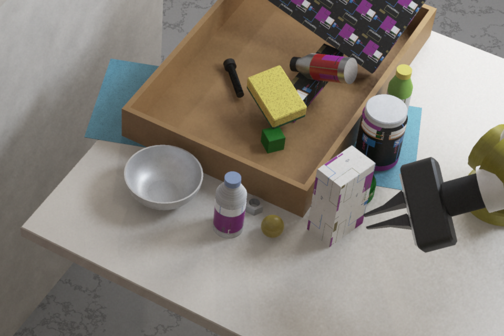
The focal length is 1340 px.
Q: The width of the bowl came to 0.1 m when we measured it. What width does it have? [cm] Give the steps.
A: Actual span ≈ 10.0 cm (from the question)
No estimate is needed, so the answer is 10.0 cm.
